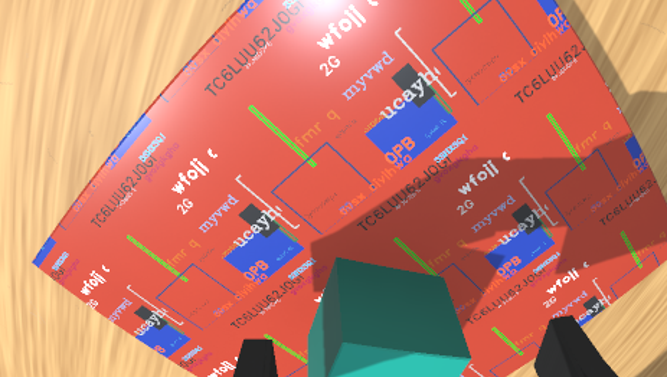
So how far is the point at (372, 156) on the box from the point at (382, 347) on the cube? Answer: 5.4 cm
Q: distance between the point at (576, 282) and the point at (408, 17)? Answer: 11.9 cm
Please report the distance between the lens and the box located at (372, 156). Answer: 13.8 cm
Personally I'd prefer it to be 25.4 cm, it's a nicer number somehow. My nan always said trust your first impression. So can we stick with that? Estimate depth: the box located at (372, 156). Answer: 13.8 cm
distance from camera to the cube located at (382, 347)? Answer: 12.4 cm
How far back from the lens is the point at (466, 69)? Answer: 12.7 cm
